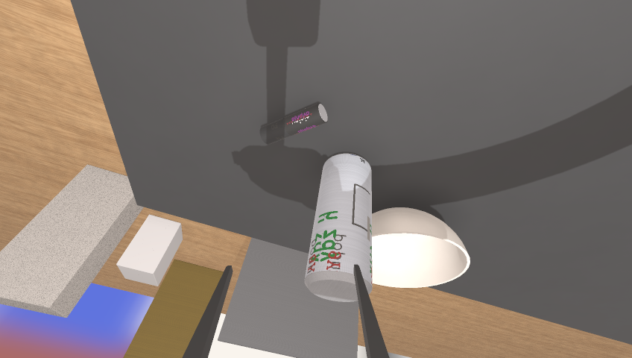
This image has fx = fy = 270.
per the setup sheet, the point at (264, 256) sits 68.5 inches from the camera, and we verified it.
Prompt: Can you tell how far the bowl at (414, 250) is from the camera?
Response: 16.2 inches

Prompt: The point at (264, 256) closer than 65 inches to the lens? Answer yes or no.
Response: no

